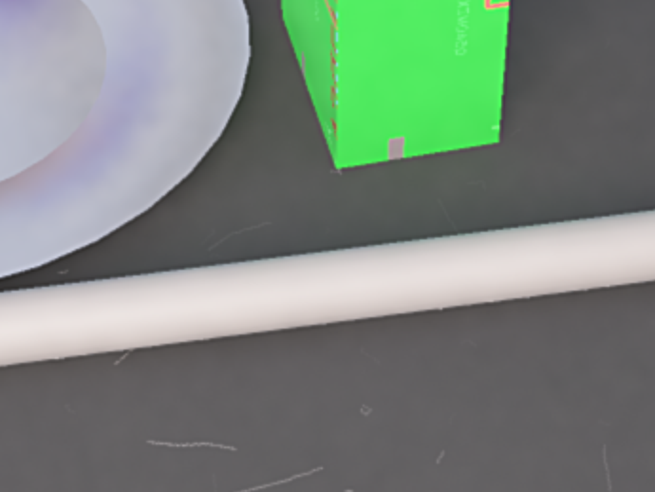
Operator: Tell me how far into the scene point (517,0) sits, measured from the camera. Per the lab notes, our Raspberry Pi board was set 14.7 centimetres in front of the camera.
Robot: Approximately 86.3 centimetres.
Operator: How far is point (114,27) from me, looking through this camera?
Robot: Approximately 84.1 centimetres.
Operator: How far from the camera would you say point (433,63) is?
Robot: Approximately 76.5 centimetres.
